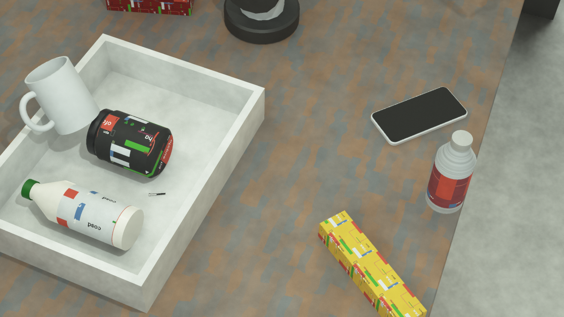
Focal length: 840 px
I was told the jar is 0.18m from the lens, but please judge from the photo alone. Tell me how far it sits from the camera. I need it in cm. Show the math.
Real size ≈ 13.1 cm
Endpoints: (89, 127), (169, 157)
Apparent size = sqrt((169 - 89)^2 + (157 - 127)^2) = 85 px
Distance from the camera = focal length * real size / apparent size = 840 * 13.1 / 85 = 129.5 cm
